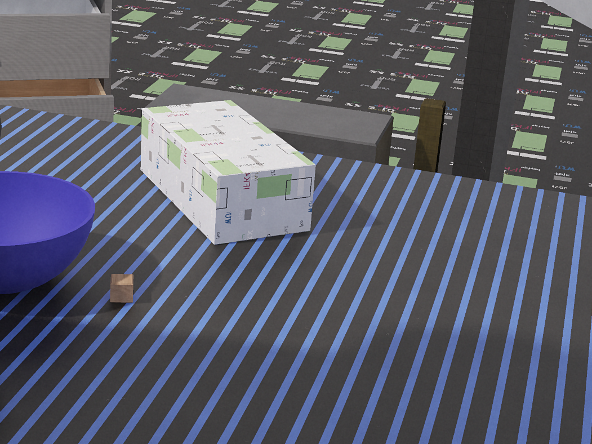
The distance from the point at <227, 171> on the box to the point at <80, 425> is 12 inches.
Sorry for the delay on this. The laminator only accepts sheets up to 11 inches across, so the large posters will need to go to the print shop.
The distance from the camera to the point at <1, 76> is 87 inches.
